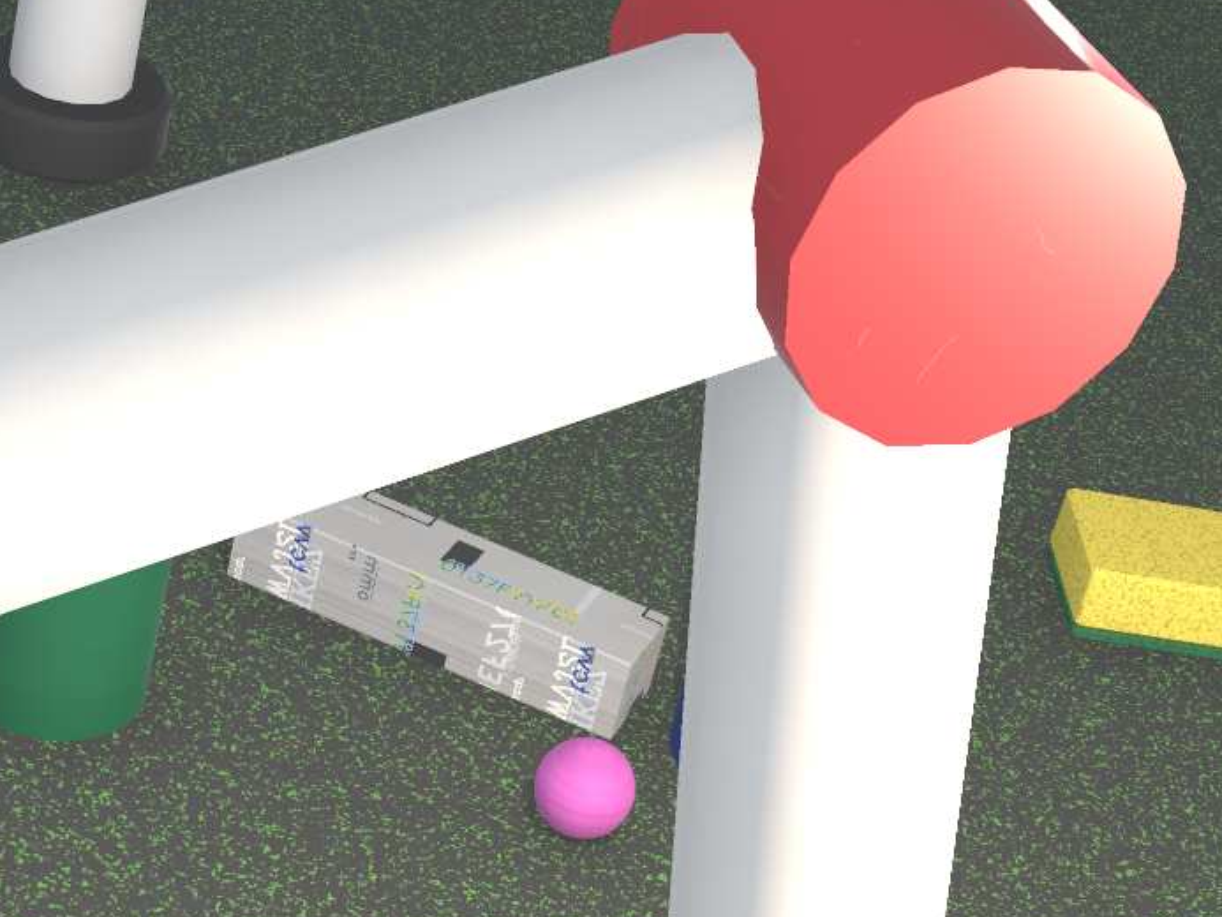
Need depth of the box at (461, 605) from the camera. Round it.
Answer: 1.4 m, roughly.
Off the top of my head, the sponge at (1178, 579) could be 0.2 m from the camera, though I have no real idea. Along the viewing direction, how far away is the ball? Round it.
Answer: About 1.3 m.
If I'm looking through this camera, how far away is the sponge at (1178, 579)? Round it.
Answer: Roughly 1.6 m.
